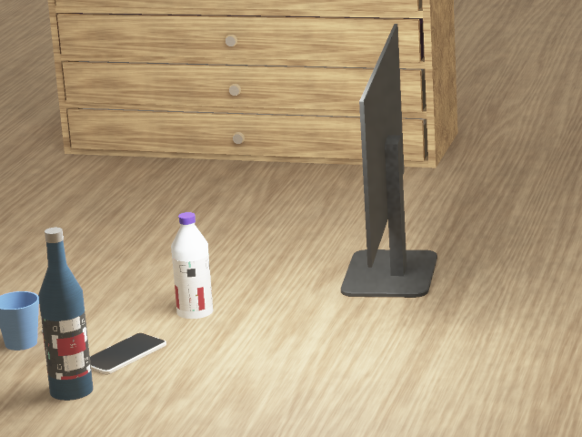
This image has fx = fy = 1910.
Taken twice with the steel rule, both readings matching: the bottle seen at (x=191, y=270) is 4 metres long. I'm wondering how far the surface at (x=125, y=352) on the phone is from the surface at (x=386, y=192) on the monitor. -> roughly 0.6 metres
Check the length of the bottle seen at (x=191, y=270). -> Roughly 0.2 metres. The 4 metres figure must have the wrong number or unit.
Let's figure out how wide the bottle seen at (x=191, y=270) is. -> 0.07 metres, roughly.
